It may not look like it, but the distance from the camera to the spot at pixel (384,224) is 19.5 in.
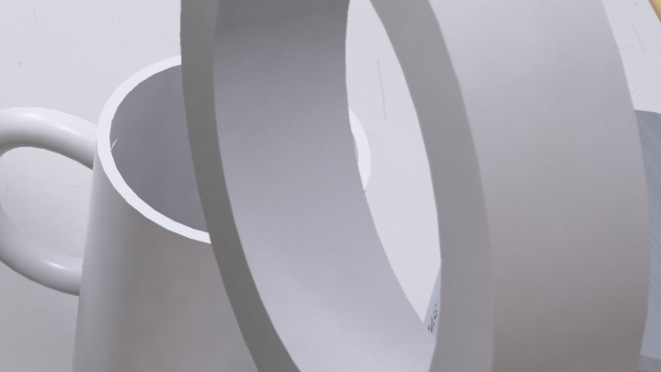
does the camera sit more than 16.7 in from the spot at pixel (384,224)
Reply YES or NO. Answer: YES.
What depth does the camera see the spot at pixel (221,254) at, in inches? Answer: That's 11.4 in.
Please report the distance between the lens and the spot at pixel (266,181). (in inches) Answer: That's 11.2 in.
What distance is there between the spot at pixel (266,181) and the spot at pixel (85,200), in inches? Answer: 8.2 in
